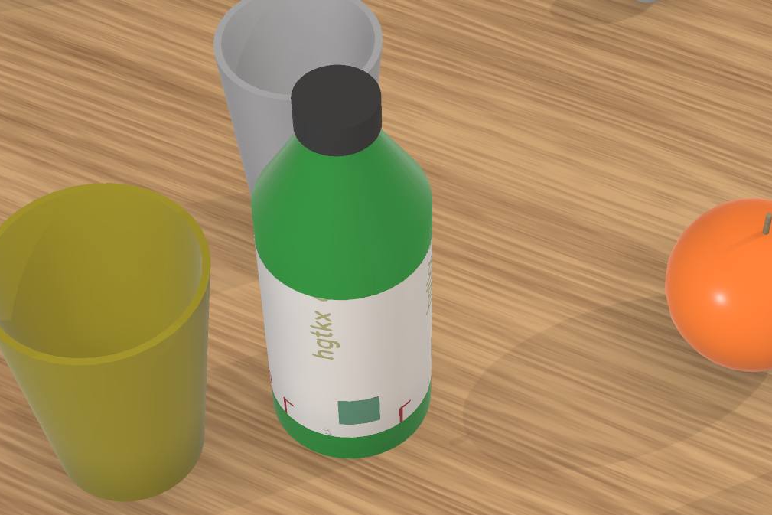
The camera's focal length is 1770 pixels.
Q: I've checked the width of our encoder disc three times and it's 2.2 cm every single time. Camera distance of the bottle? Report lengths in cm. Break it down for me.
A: Real size ~ 6.2 cm
Endpoints: (257, 261), (431, 261)
Size in pixels = 431 - 257 = 174 px
Distance from the camera = focal length * real size / size in pixels = 1770 * 6.2 / 174 = 63.1 cm
